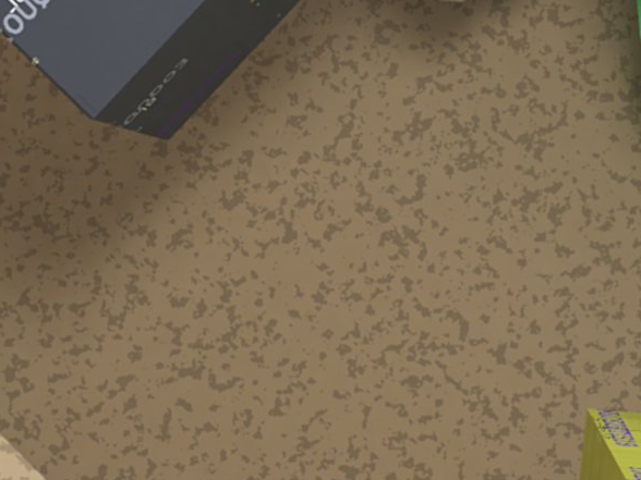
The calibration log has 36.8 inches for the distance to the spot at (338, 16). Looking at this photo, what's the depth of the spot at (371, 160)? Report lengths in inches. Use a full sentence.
The distance between the lens and the spot at (371, 160) is 36.4 inches.
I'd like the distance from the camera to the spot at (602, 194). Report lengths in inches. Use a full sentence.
The range from the camera to the spot at (602, 194) is 36.2 inches.
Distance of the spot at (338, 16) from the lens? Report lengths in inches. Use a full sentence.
Relative to the camera, the spot at (338, 16) sits at a depth of 36.8 inches.
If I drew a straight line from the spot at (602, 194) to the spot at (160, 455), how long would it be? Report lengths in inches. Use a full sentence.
Going straight from the spot at (602, 194) to the spot at (160, 455) covers 6.1 inches.
